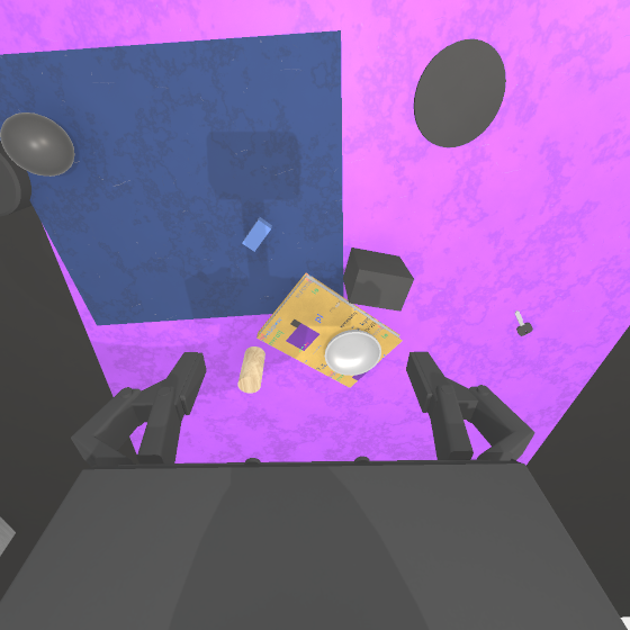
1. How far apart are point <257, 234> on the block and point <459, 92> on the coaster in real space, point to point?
26.9 centimetres
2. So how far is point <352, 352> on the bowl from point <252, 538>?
43.3 centimetres
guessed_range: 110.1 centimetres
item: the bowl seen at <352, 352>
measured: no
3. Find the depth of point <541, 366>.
56.5 centimetres
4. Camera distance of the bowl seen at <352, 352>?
50.5 centimetres
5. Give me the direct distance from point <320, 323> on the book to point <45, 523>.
264.8 centimetres
